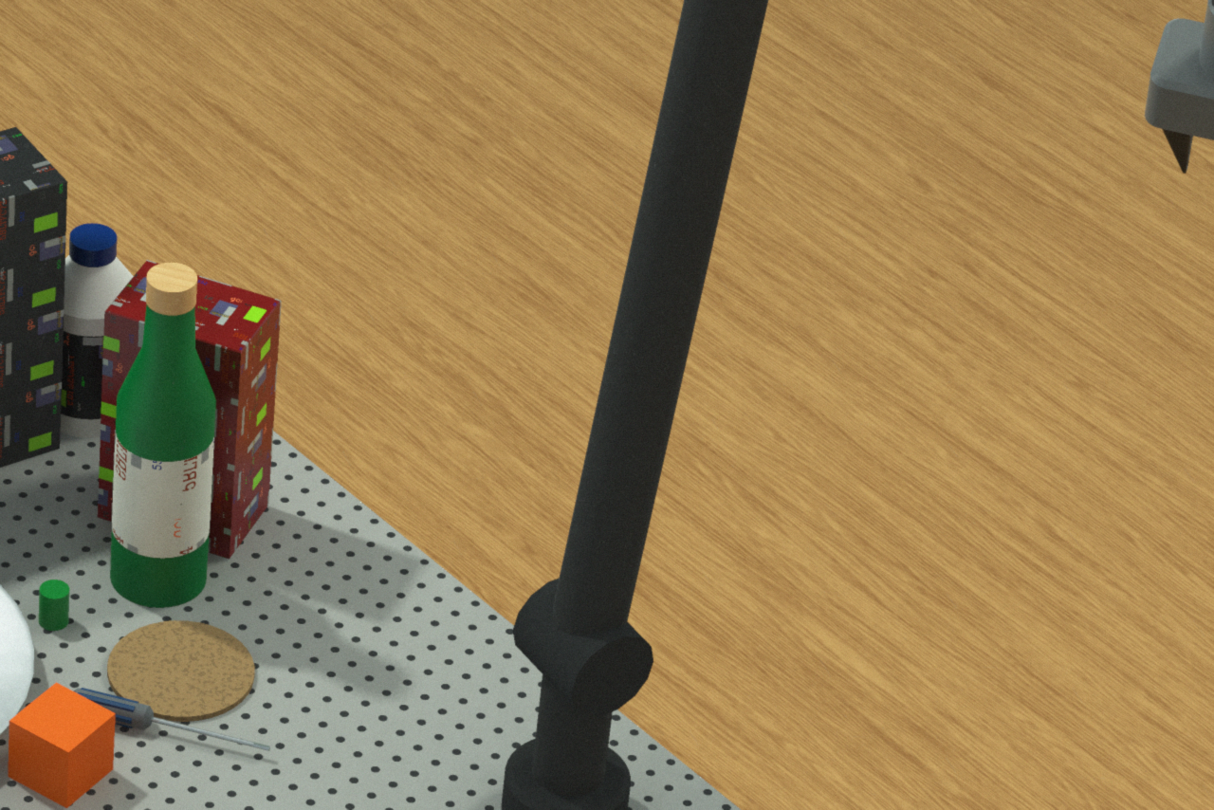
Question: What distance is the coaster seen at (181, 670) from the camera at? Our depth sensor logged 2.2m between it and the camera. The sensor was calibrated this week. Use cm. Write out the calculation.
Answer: Distance from the camera = 220.0 cm (given)
No estimate is needed, so the answer is 220.0 cm.
